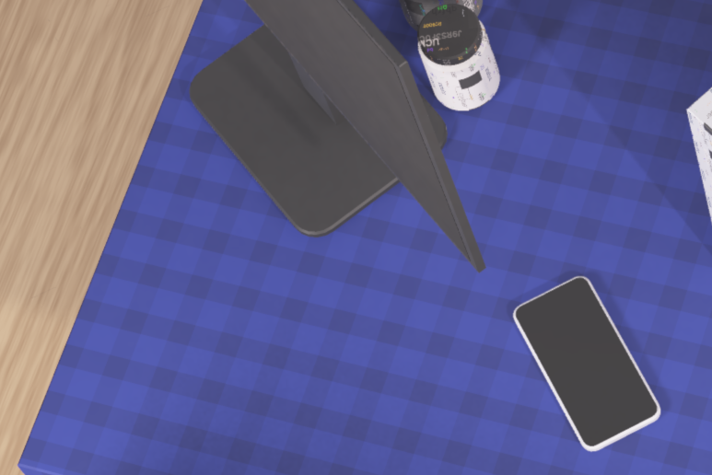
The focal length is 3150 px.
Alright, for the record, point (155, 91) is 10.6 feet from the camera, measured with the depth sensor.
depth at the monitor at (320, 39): 7.2 feet
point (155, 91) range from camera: 10.6 feet
